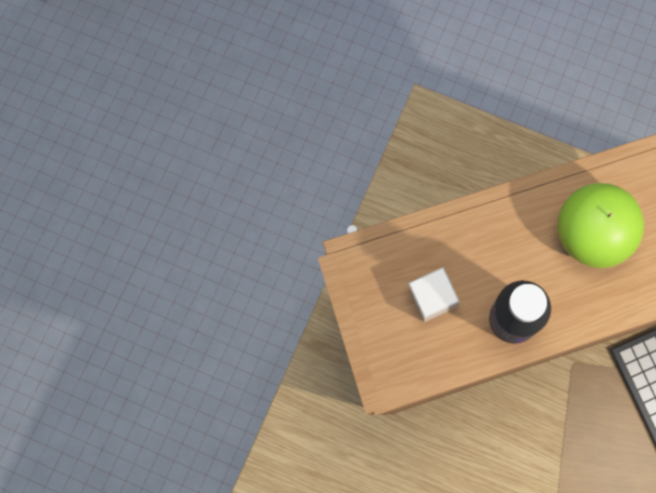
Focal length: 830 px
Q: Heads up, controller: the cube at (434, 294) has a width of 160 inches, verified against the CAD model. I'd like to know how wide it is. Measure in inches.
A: About 1.5 inches, going by the photo. Is 160 inches a typo?
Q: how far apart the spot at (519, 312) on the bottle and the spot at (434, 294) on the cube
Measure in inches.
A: 4.5 inches
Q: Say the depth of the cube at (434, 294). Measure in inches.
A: 30.8 inches
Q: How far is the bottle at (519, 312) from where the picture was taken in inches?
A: 27.3 inches
